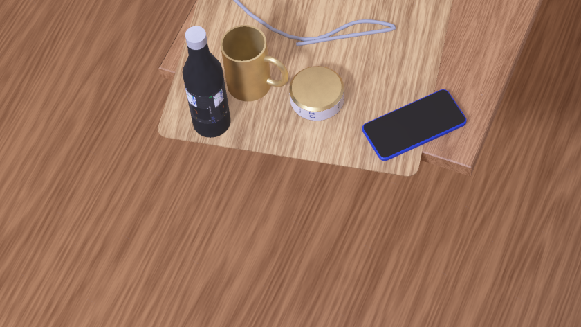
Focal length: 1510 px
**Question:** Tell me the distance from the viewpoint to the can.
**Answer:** 2.32 m

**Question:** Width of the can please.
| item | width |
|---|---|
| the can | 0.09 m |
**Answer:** 0.09 m

